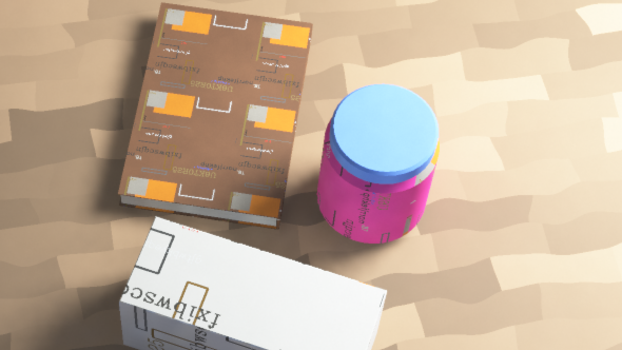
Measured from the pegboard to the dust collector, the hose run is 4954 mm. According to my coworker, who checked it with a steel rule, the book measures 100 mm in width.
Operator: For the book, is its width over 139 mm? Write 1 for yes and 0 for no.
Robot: 0
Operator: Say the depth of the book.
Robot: approx. 973 mm
